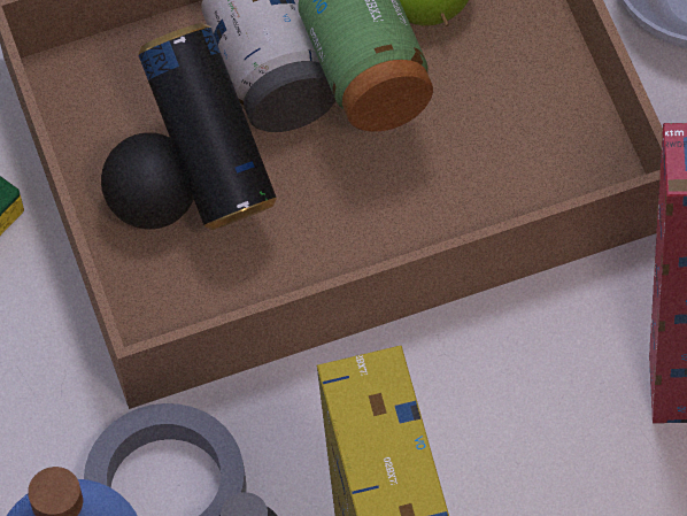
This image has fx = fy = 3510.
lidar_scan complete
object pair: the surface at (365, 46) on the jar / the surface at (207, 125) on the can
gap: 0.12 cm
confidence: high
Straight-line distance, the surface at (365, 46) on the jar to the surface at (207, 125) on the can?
0.12 cm can't be right. It looks like about 0.12 m.
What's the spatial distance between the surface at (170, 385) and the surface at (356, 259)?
About 0.16 m.
